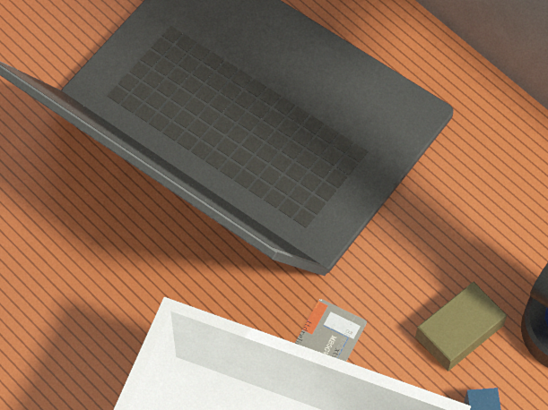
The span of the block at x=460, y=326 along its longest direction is 0.08 m.
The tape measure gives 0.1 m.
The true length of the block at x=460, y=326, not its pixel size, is 0.1 m.
